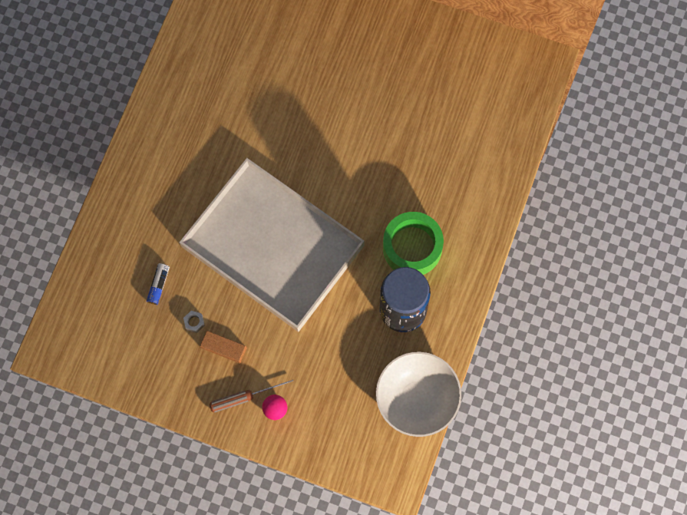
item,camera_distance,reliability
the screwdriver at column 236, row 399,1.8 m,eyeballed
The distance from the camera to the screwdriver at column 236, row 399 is 2.2 m.
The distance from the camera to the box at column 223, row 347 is 2.2 m.
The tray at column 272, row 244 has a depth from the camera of 2.3 m.
